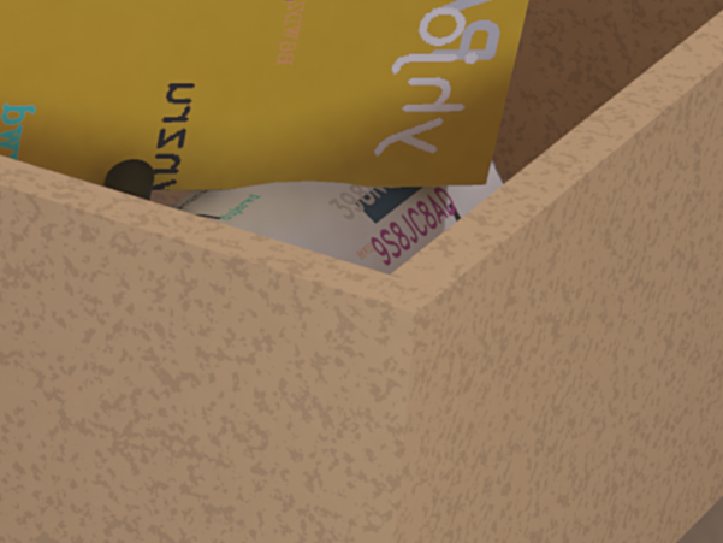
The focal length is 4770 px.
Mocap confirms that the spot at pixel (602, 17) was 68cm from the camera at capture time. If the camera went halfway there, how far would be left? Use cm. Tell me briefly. That would be 34 cm.
